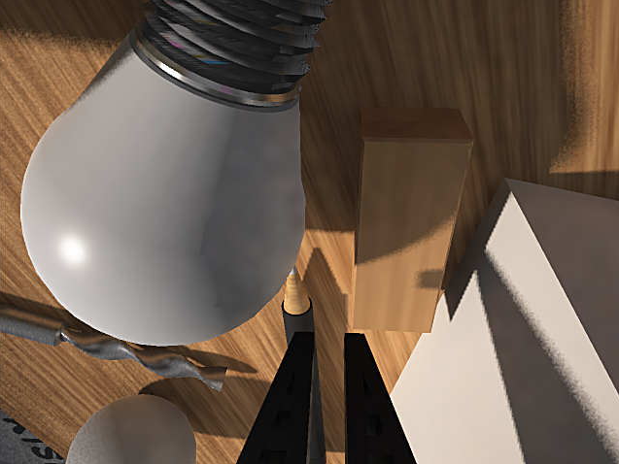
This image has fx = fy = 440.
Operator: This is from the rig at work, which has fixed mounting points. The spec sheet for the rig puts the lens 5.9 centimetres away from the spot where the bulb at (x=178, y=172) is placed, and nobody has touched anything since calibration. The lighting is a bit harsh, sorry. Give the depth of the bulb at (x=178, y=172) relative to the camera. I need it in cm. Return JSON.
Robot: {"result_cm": 5.9}
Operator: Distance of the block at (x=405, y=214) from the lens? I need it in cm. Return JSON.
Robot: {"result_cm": 9.1}
